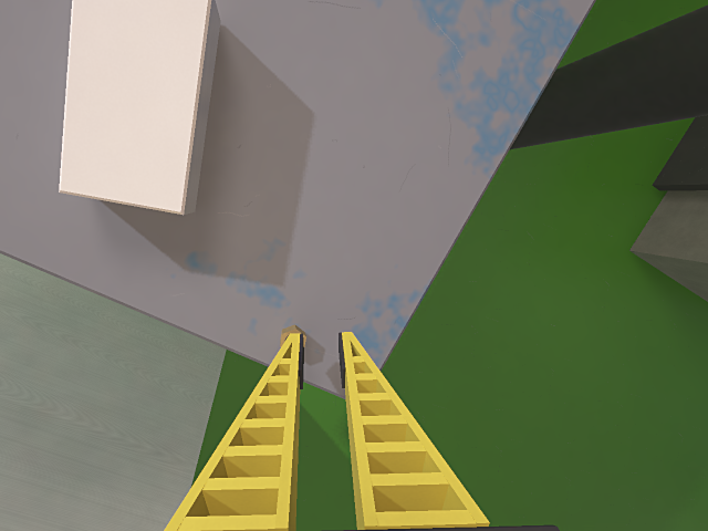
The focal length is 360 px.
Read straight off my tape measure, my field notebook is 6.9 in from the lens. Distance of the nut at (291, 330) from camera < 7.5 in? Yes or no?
Yes
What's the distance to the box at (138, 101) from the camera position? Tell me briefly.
The distance between the lens and the box at (138, 101) is 3.9 in.
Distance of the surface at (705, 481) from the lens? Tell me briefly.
The distance from the camera to the surface at (705, 481) is 66.1 in.
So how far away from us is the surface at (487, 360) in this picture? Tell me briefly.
In camera coordinates, the surface at (487, 360) has a depth of 51.4 in.
